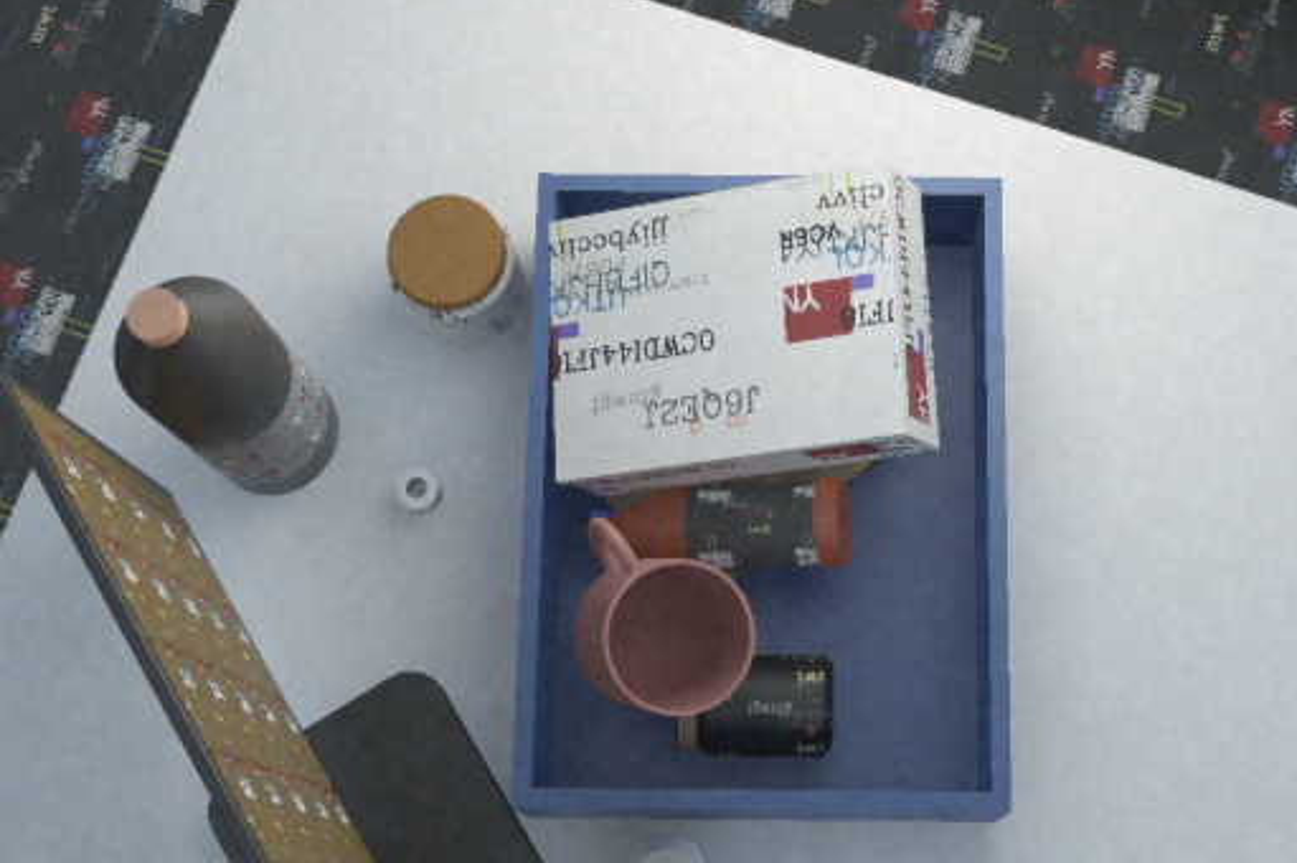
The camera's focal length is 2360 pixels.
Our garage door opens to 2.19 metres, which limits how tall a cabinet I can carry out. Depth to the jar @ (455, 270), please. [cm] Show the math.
True size ≈ 8.2 cm
Endpoints: (398, 299), (512, 242)
Apparent size = √((512 - 398)² + (299 - 242)²) = 127 px
Depth = focal length · true size / apparent size = 2360 · 8.2 / 127 = 152.4 cm
